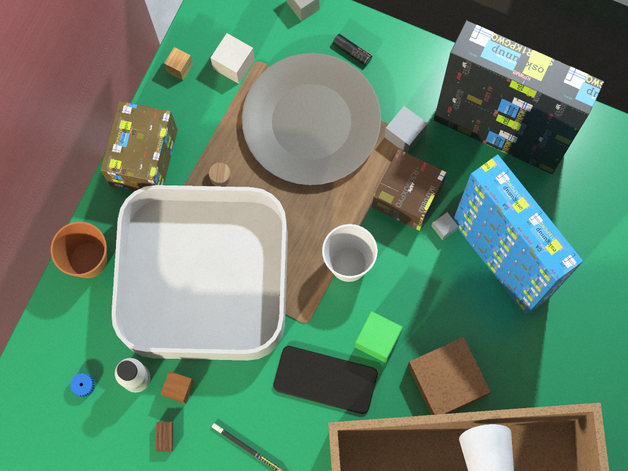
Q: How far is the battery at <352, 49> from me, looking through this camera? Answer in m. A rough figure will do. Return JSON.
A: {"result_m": 2.1}
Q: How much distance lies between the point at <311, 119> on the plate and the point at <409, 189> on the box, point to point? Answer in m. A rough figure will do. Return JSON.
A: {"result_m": 0.2}
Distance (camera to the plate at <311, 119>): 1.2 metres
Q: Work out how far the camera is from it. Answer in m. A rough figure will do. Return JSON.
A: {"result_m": 1.2}
